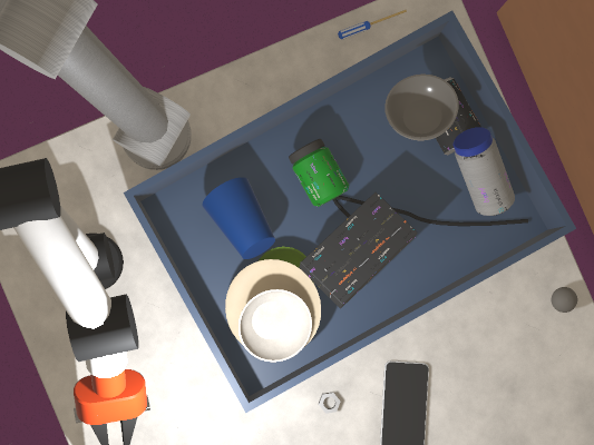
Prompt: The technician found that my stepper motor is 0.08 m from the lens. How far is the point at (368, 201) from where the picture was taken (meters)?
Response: 1.9 m

